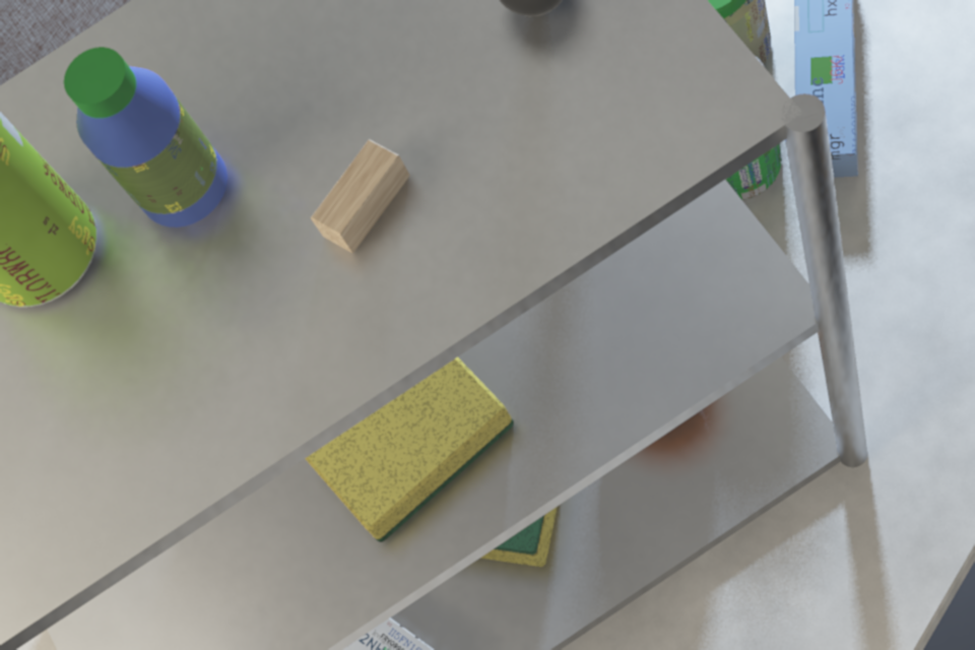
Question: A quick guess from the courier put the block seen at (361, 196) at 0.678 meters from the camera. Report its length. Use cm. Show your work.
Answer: Distance ≈ 88.7 cm
Edges: (329, 239), (393, 152)
Size in pixels = sqrt((393 - 329)^2 + (239 - 152)^2) = 108 px
Focal length ≈ 1850 px
Actual size = distance * size in pixels / focal length = 88.7 * 108 / 1850 = 5.2 cm
